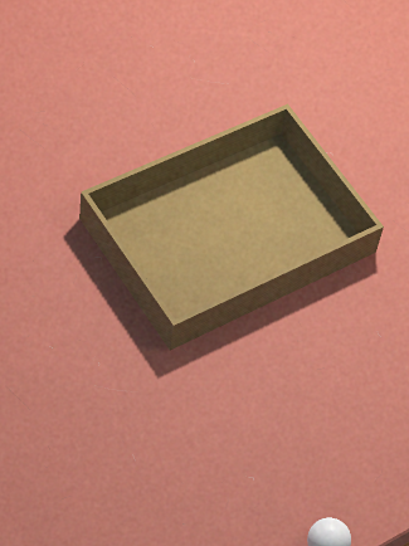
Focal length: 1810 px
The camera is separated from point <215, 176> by 1.7 meters.
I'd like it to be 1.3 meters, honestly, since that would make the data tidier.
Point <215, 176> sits 1.7 meters from the camera.
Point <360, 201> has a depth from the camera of 1.7 meters.
